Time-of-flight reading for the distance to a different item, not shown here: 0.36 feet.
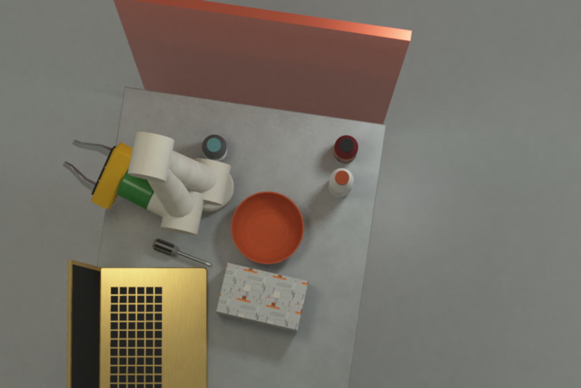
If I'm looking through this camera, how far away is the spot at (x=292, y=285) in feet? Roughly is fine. approx. 17 feet
